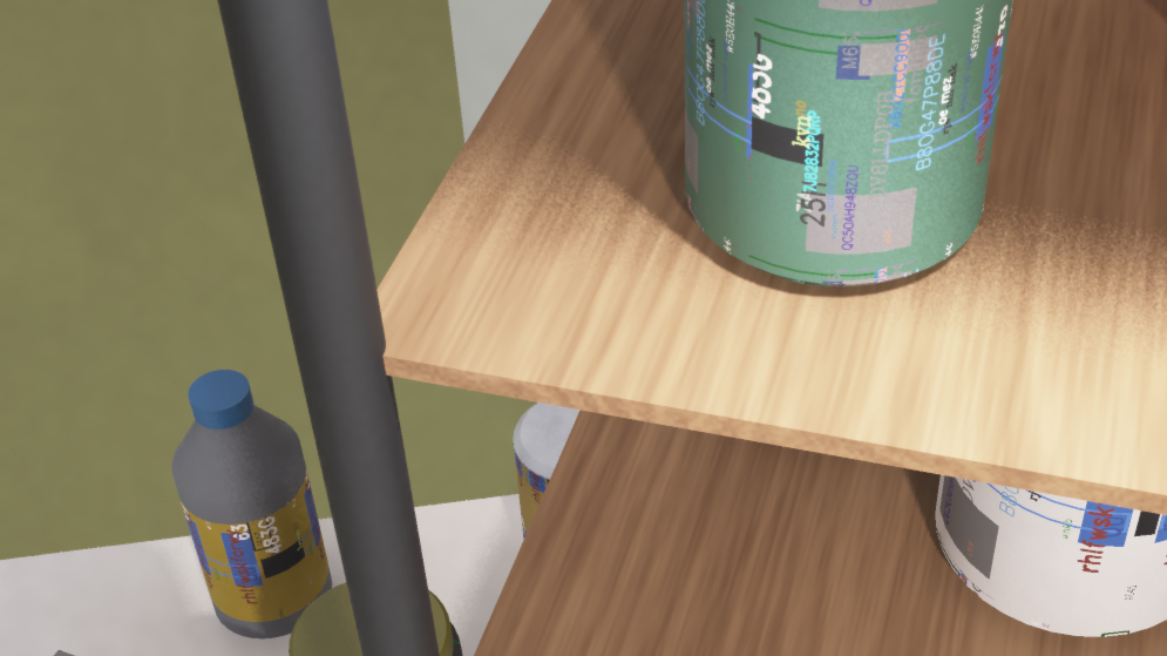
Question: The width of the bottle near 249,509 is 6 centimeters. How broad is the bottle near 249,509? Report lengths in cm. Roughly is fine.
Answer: 6 centimeters

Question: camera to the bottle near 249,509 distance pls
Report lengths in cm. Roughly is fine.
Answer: around 82 centimeters

